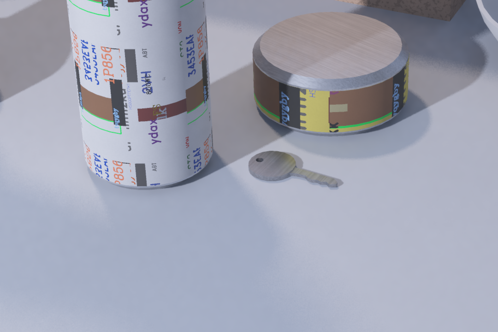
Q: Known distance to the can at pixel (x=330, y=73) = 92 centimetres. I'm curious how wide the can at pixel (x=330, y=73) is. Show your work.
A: Distance ~ 92.0 cm (as stated)
Edge pixels: (253, 74), (408, 74)
Size in pixels = 408 - 253 = 155 px
Focal length ~ 1340 px
Real size = distance * size in pixels / focal length = 92.0 * 155 / 1340 = 10.6 cm
